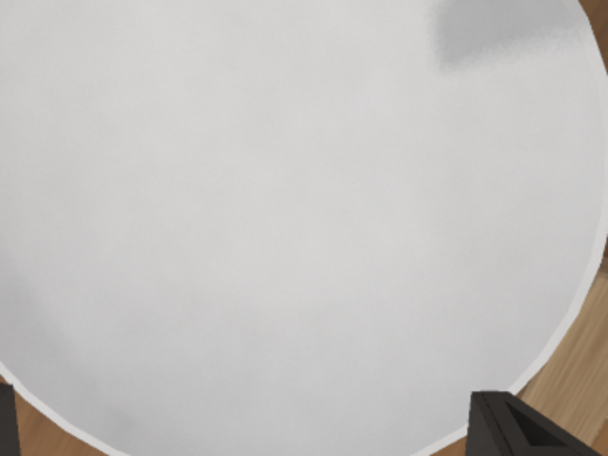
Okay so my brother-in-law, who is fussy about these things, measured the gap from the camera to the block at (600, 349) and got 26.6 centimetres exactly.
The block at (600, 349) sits 26.6 centimetres from the camera.
